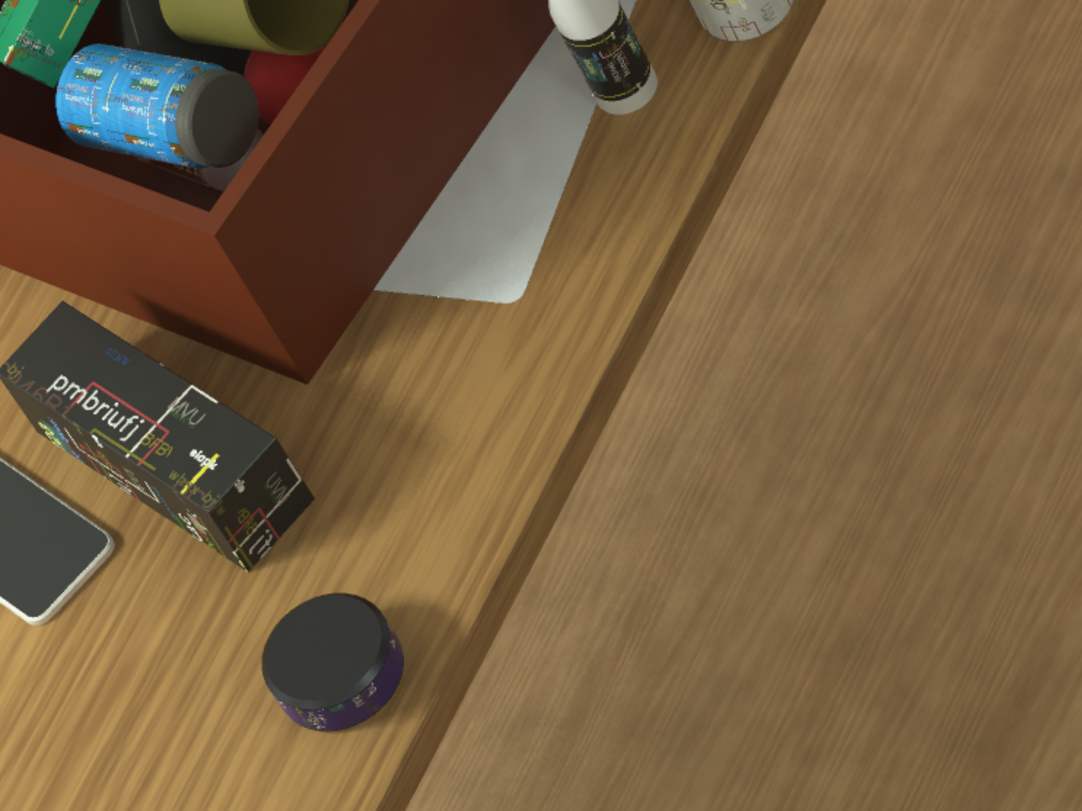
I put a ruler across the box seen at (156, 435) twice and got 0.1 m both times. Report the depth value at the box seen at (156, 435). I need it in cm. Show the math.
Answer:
Physical size ≈ 10.0 cm (as stated)
Endpoints: (121, 486), (190, 383)
Size in the image = √((190 - 121)² + (486 - 383)²) = 124 px
Focal length ≈ 6310 px
Depth = focal length · physical size / size in the image = 6310 · 10.0 / 124 = 508.9 cm
